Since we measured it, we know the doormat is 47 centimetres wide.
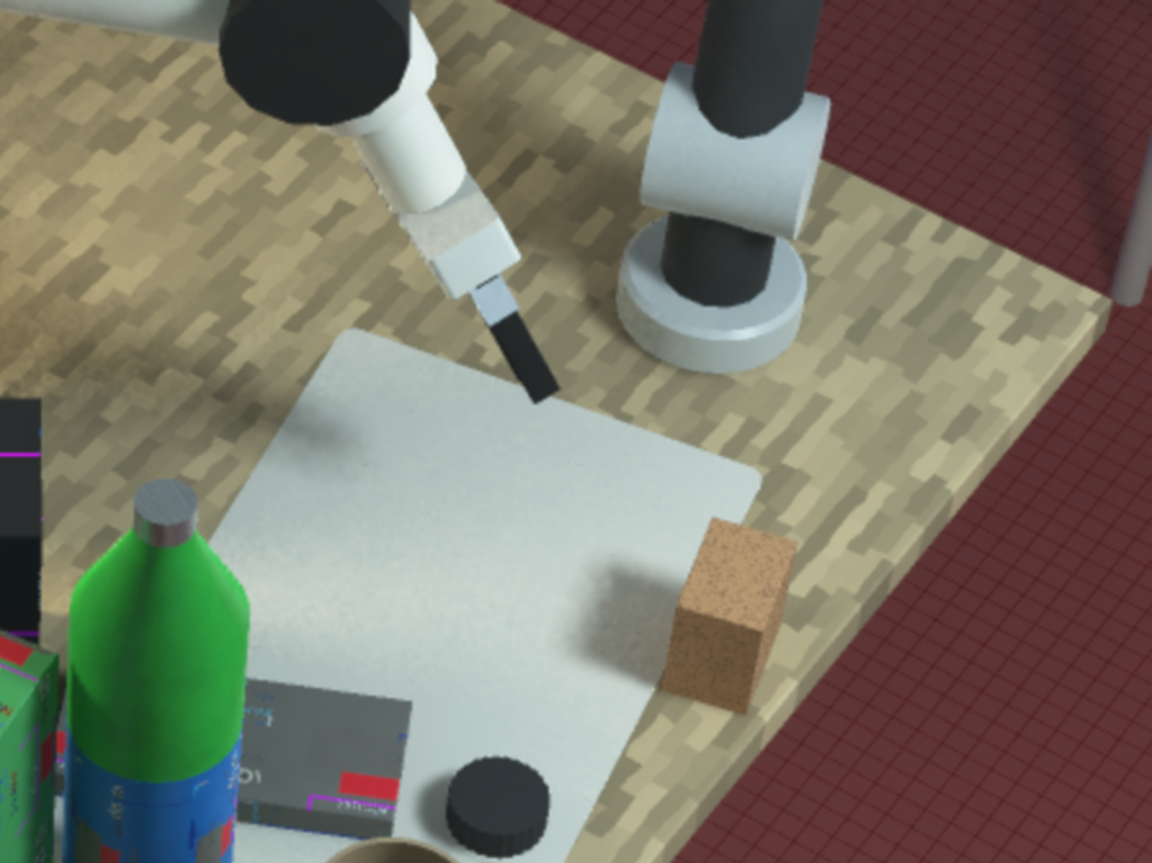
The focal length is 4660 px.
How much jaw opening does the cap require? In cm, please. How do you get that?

Depth ≈ 246.8 cm
Edge pixels: (447, 801), (547, 812)
Span in the image = √((547 - 447)² + (812 - 801)²) = 101 px
Physical span = depth × span in the image / focal length = 246.8 × 101 / 4660 = 5.3 cm
